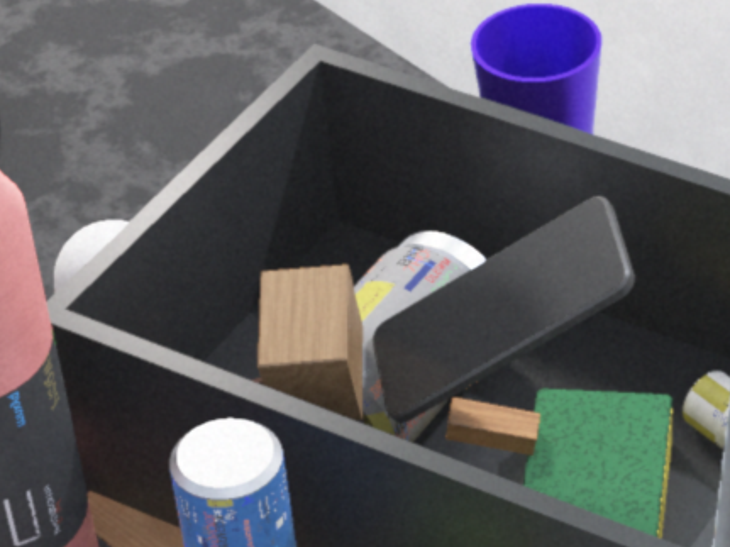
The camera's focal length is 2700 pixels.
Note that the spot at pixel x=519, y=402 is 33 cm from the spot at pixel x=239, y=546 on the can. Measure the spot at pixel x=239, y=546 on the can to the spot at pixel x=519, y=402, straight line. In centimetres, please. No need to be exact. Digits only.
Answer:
33
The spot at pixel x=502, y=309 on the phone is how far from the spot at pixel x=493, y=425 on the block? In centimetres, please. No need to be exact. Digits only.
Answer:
9
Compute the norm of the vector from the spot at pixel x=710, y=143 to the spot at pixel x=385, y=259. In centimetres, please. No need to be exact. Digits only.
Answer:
77
